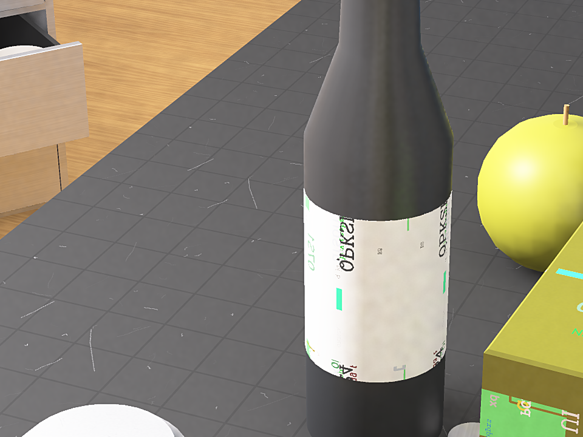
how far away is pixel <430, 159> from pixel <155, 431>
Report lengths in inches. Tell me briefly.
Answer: The straight-line distance between pixel <155, 431> and pixel <430, 159> is 7.8in.
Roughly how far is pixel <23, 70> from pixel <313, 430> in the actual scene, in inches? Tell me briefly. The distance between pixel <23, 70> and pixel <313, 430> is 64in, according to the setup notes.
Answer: Going straight from pixel <23, 70> to pixel <313, 430> covers 64in.
